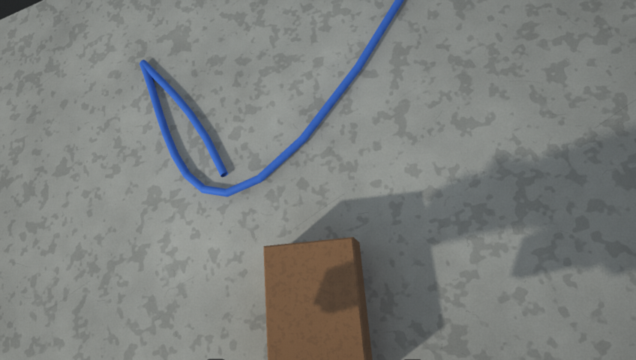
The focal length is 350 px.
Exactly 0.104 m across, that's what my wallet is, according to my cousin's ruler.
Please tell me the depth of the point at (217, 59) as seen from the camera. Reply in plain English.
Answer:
In camera coordinates, the point at (217, 59) has a depth of 0.242 m.
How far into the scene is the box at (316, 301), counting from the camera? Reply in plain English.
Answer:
Measured from the camera, the box at (316, 301) is 0.156 m away.
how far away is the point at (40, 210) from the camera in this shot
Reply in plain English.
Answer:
Relative to the camera, the point at (40, 210) sits at a depth of 0.24 m.
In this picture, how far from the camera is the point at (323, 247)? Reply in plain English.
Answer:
The distance between the lens and the point at (323, 247) is 0.161 m.
